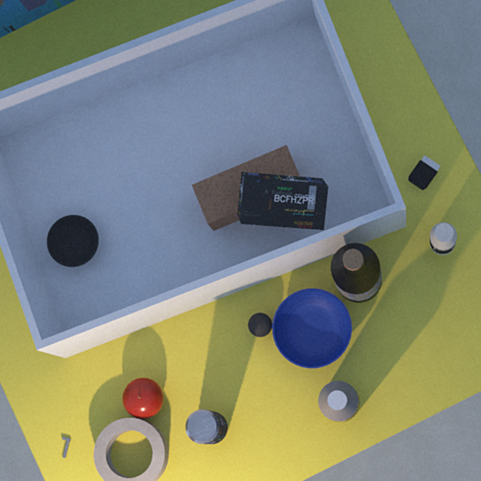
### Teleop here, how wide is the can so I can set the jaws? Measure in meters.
0.05 metres

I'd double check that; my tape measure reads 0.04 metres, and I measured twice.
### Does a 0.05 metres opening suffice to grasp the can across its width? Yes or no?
yes

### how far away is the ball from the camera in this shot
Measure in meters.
2.11 metres

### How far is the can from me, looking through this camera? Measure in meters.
2.02 metres

